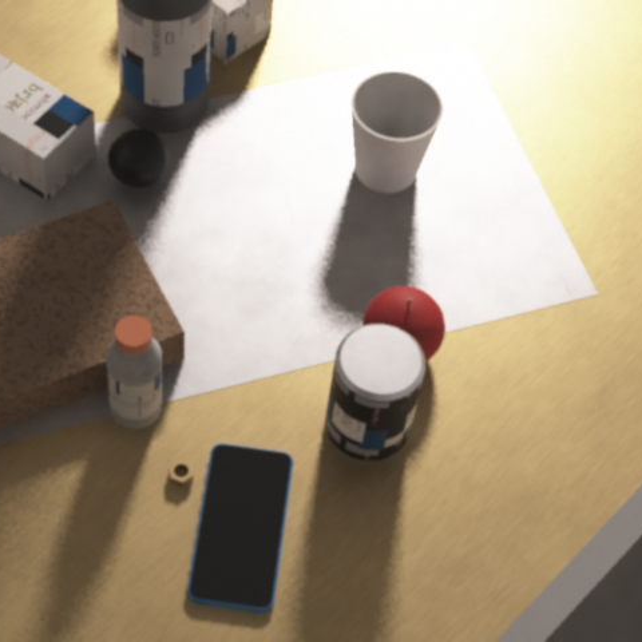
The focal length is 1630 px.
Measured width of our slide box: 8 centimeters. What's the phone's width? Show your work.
Depth ≈ 135.2 cm
Edge pixels: (198, 521), (283, 534)
Span in pixels = √((283 - 198)² + (534 - 521)²) = 86 px
Physical span = depth × span in pixels / focal length = 135.2 × 86 / 1630 = 7.1 cm
